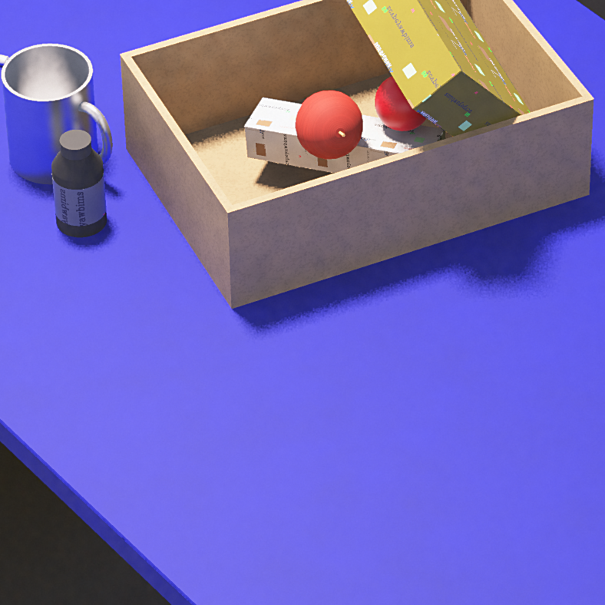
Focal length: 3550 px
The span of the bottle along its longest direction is 0.11 meters.
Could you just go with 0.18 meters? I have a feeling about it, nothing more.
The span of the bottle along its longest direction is 0.11 meters.
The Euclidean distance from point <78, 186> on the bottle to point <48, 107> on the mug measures 0.09 meters.
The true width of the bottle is 0.05 meters.
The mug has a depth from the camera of 3.43 meters.
